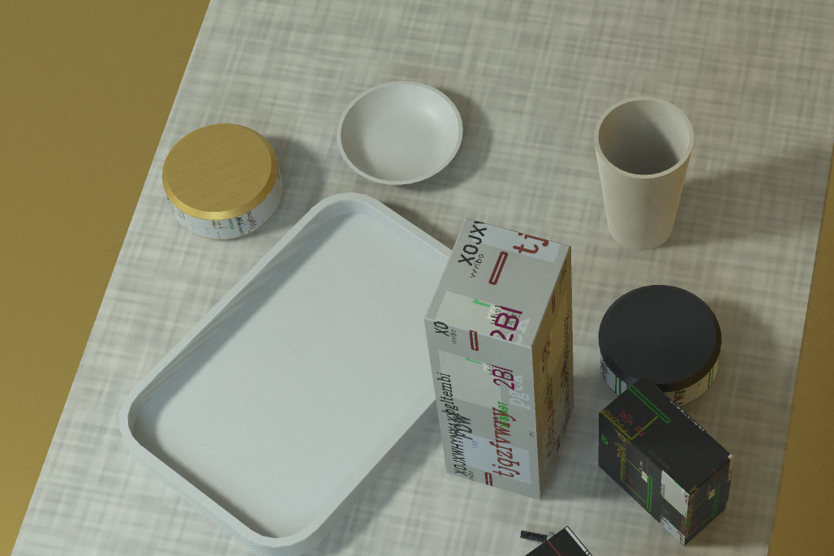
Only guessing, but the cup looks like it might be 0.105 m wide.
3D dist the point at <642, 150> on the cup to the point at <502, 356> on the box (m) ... 0.294
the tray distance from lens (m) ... 1.402
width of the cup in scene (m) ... 0.061
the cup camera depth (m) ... 1.425
